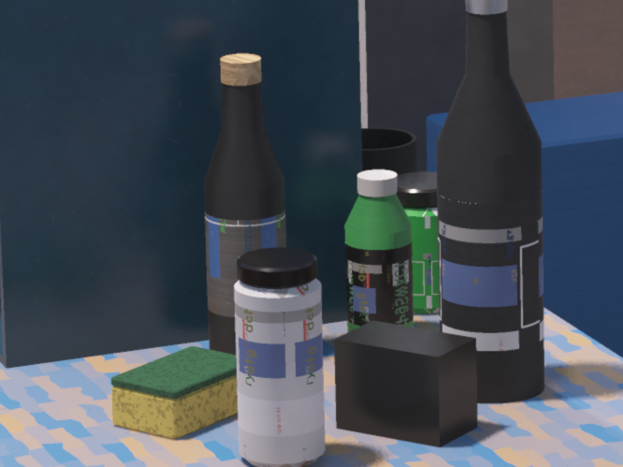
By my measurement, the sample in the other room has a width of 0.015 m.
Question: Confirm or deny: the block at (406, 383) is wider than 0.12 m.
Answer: No.

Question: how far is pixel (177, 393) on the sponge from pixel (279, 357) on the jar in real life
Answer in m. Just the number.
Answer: 0.12

